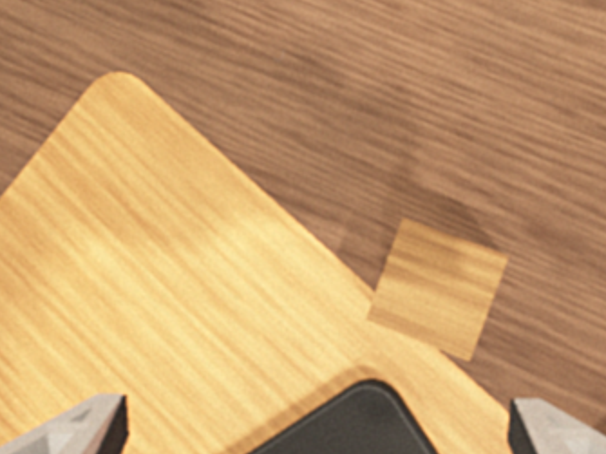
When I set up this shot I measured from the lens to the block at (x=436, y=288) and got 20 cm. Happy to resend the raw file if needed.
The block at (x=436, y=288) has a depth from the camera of 20 cm.
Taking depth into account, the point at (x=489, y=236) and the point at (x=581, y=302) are 3.1 cm apart.
